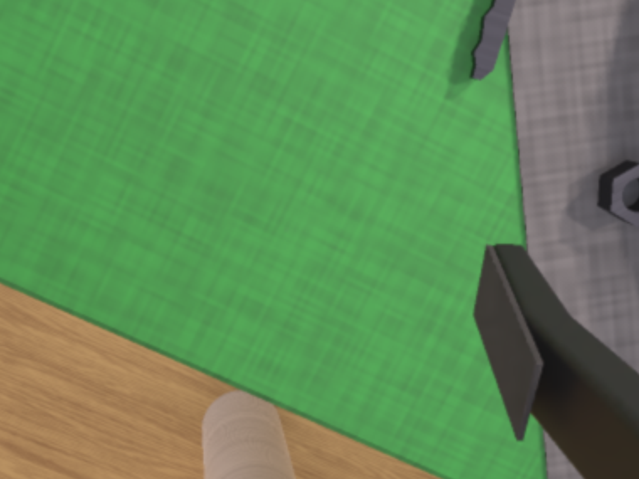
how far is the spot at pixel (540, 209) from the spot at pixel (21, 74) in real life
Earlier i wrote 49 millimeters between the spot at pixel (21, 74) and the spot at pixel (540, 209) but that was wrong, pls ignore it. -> 124 millimeters
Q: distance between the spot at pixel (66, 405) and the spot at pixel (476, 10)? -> 825 millimeters
